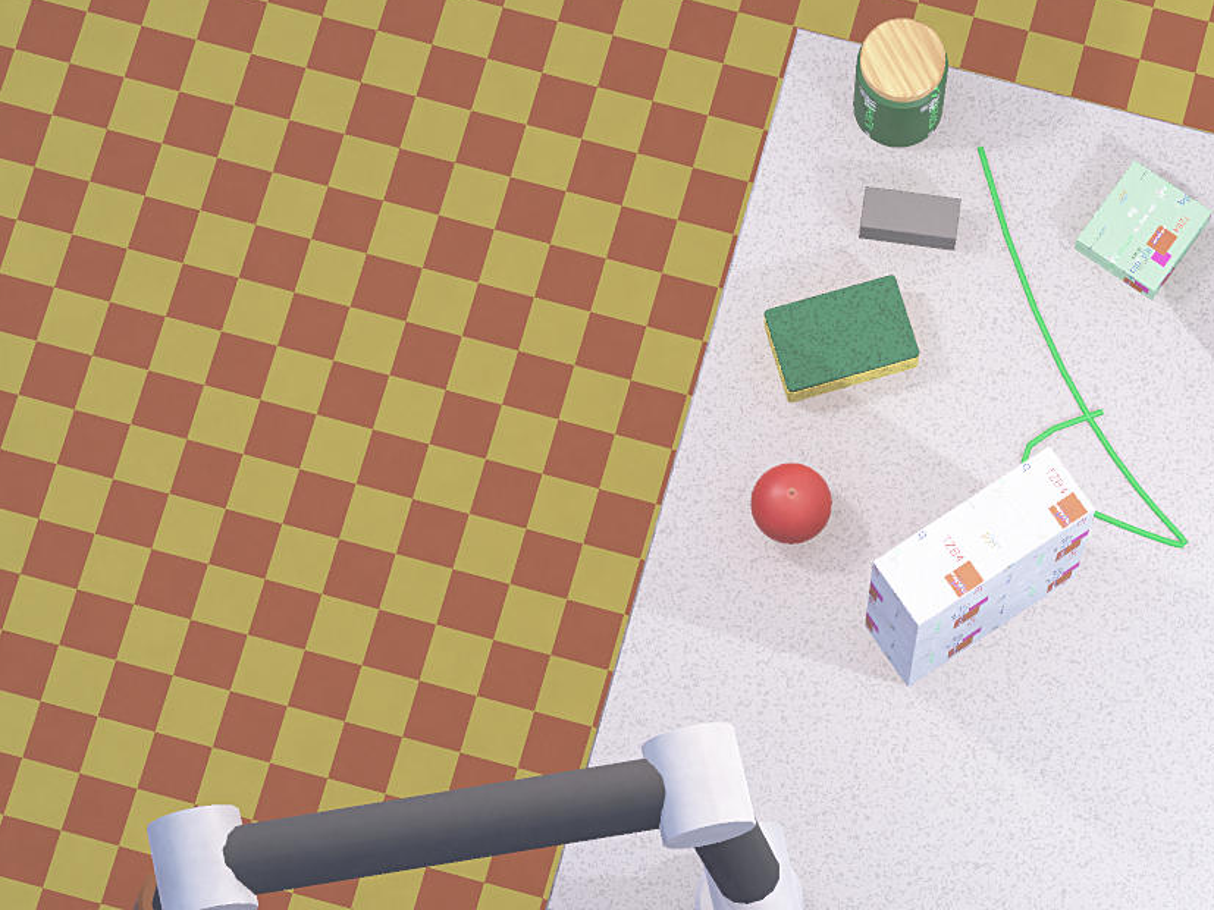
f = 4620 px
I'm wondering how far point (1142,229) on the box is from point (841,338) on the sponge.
0.27 m
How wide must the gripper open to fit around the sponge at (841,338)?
0.08 m
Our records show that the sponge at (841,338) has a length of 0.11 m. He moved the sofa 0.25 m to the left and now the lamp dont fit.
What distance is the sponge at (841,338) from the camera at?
3.63 m
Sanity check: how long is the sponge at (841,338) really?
0.11 m
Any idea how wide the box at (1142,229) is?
0.08 m
